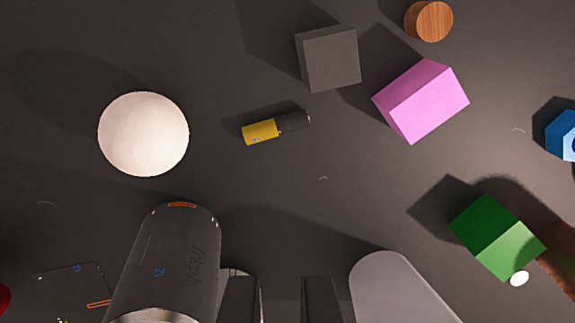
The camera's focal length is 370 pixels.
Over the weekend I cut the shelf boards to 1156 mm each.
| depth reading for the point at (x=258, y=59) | 268 mm |
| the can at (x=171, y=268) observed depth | 230 mm |
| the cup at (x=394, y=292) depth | 299 mm |
